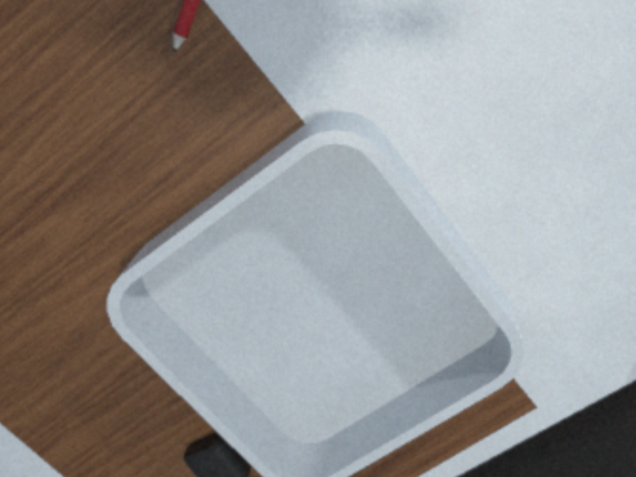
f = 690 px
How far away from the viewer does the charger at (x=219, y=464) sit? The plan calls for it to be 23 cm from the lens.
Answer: 50.7 cm
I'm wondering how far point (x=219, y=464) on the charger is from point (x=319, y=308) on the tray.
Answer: 14.1 cm
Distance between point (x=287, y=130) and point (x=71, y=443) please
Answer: 29.8 cm
